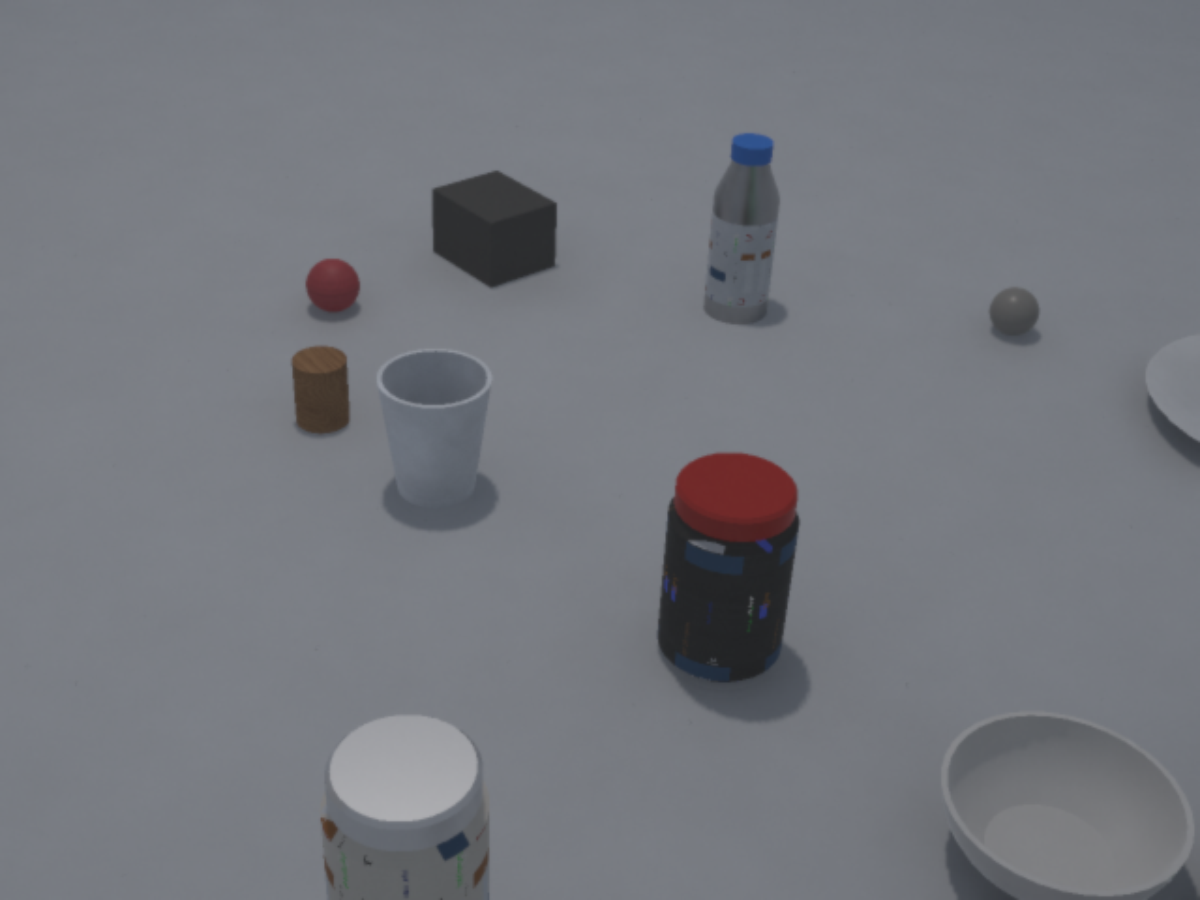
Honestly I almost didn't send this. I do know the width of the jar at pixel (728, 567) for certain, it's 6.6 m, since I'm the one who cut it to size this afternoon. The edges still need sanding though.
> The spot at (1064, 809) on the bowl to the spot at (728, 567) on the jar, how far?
20.2 cm.
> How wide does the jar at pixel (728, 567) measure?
I think there's been a mix-up: it looks like 6.6 cm, not 6.6 m.
